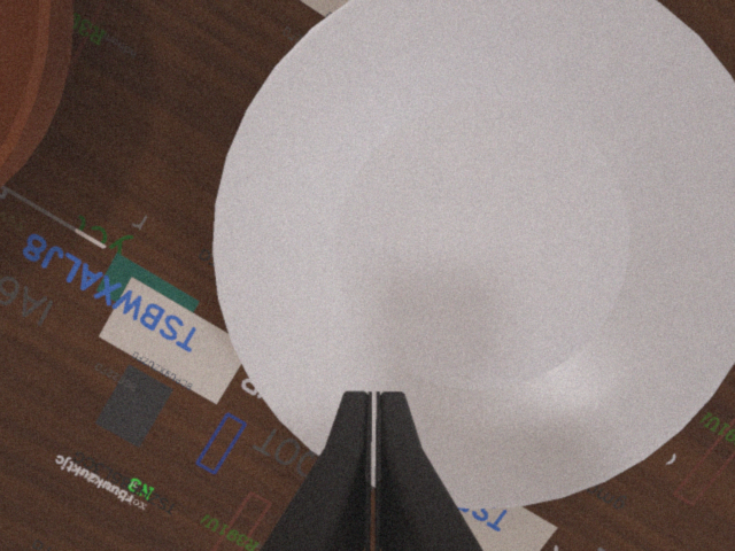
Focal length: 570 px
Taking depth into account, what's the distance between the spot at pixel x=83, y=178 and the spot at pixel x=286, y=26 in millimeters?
98 mm.
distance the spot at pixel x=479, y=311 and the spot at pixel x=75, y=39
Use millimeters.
186 mm.
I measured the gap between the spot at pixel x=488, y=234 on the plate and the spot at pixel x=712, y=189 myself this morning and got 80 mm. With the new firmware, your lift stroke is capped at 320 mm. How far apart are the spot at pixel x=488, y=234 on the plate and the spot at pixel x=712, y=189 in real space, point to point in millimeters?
80 mm.
